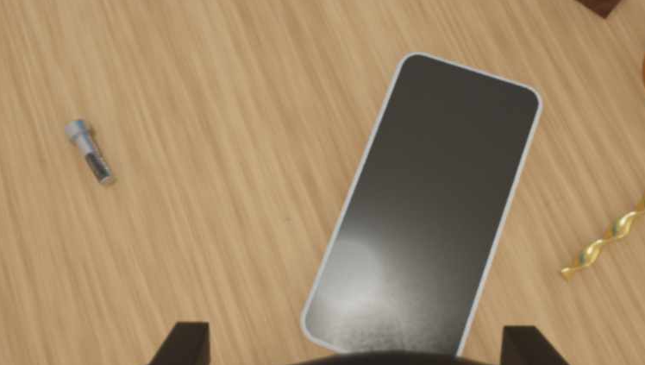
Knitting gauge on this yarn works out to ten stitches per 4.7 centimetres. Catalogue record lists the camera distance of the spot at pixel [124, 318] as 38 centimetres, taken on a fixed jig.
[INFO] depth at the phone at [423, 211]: 37 centimetres.
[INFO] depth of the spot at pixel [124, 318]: 38 centimetres.
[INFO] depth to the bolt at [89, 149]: 39.4 centimetres.
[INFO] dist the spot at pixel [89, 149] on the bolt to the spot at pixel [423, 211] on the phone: 20.3 centimetres.
